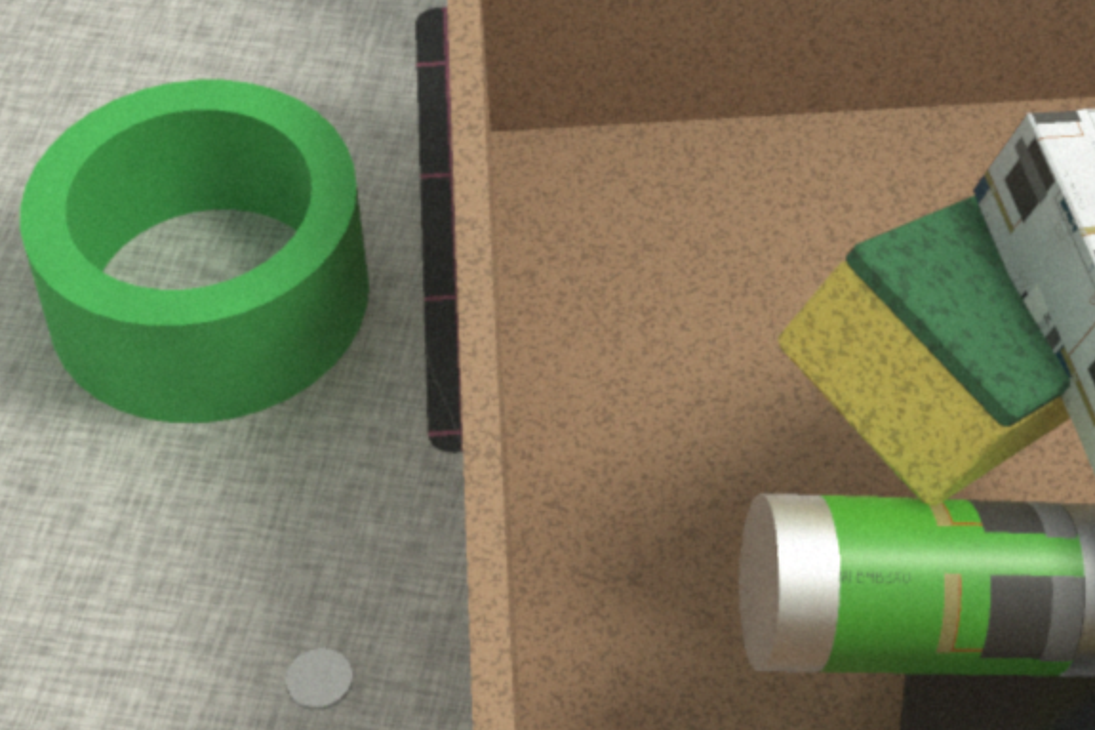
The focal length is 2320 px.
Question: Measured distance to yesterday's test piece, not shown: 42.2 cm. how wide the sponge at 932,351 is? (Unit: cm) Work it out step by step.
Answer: Distance from the camera ≈ 60.3 cm
Opposite edges: (840, 411), (1020, 294)
Size in the image = √((1020 − 840)² + (411 − 294)²) = 215 px
Real size = distance from the camera × size in the image ÷ focal length = 60.3 × 215 ÷ 2320 = 5.6 cm
